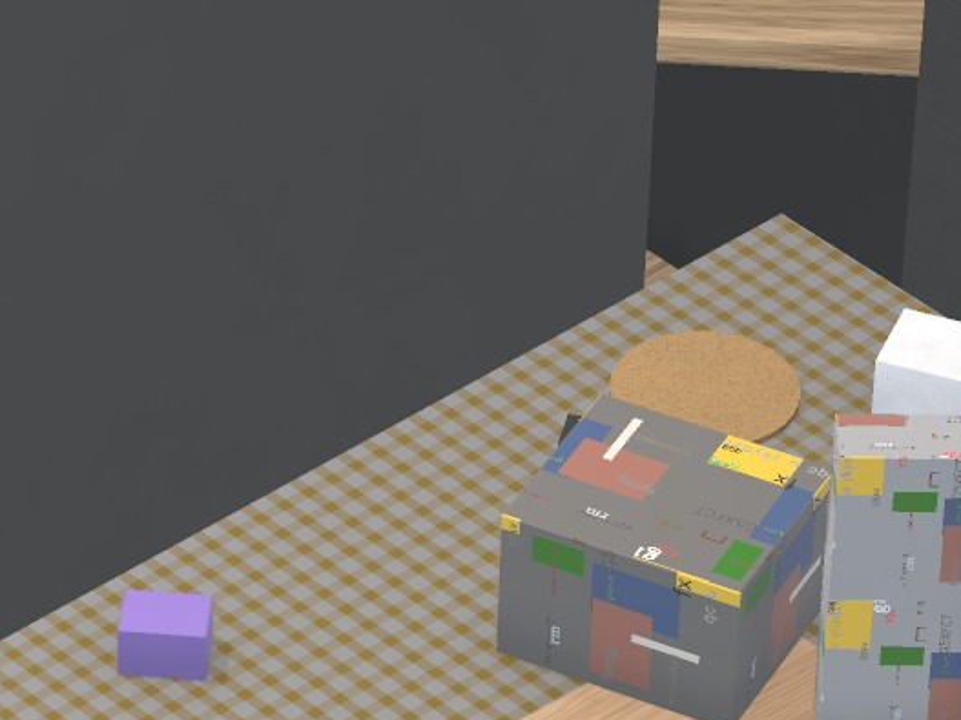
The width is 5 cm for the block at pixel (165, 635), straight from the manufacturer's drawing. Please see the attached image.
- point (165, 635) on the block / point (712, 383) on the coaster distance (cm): 40
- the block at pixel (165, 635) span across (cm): 5
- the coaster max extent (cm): 10
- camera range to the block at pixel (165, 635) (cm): 401
